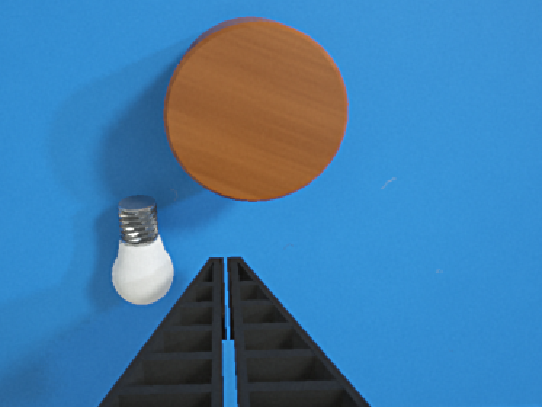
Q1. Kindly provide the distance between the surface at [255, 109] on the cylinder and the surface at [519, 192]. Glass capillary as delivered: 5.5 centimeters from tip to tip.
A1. Somewhere around 9.8 centimeters.

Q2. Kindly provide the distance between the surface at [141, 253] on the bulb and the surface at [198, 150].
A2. Looks like 4.2 centimeters.

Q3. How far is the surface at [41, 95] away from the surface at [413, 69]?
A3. 11 centimeters or so.

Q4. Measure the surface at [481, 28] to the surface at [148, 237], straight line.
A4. Somewhere around 11.3 centimeters.

